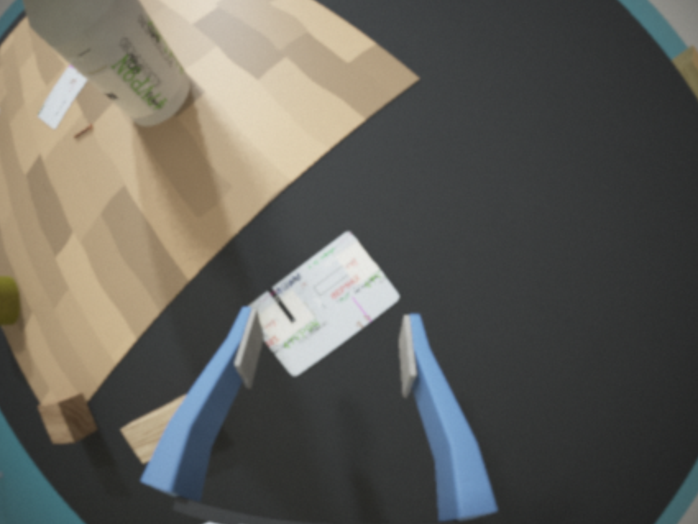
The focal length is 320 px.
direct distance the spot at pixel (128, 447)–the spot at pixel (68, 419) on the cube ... 5.5 cm
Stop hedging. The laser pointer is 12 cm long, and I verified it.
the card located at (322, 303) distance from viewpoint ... 19.8 cm
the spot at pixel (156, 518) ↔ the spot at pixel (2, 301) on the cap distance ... 23.5 cm
